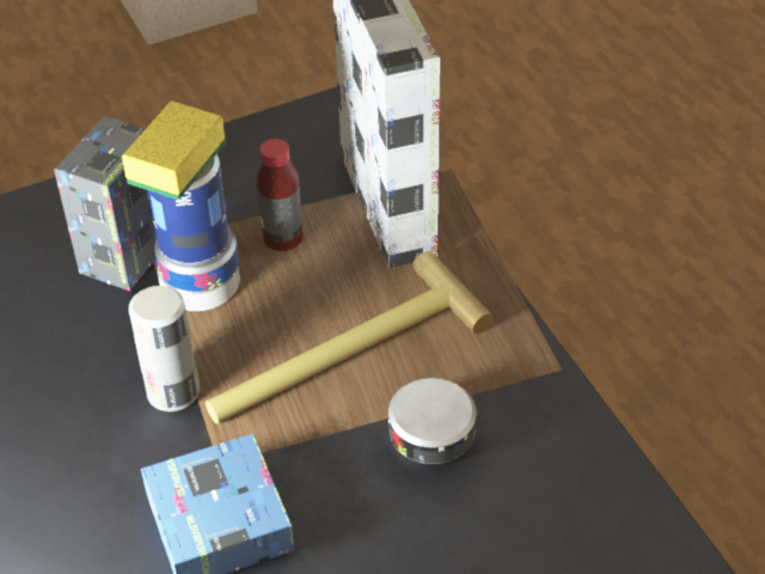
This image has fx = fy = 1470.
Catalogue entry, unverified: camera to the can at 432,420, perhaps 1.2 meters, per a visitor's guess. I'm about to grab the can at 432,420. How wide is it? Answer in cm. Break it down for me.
Depth ≈ 140.8 cm
Endpoints: (389, 420), (475, 420)
Span in the image = 475 − 389 = 86 px
True span = depth × span in the image ÷ focal length = 140.8 × 86 ÷ 1470 = 8.2 cm
